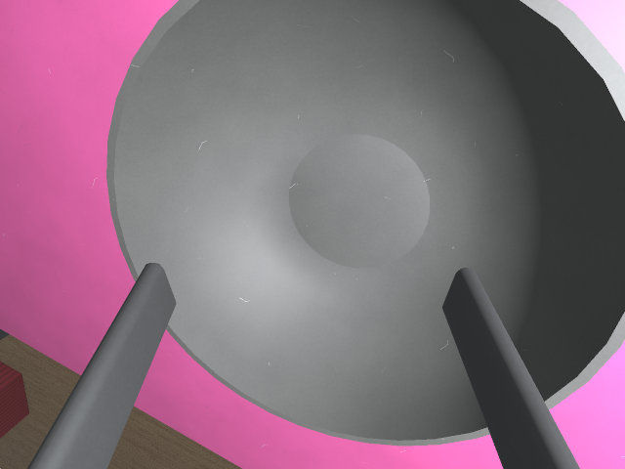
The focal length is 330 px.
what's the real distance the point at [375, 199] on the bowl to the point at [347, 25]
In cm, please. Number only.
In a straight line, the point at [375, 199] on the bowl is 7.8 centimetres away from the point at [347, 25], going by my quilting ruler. 7.8
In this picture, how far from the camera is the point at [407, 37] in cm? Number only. 10.9
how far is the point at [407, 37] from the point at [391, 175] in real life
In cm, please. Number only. 6.1
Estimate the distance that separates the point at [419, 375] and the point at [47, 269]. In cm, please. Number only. 30.8
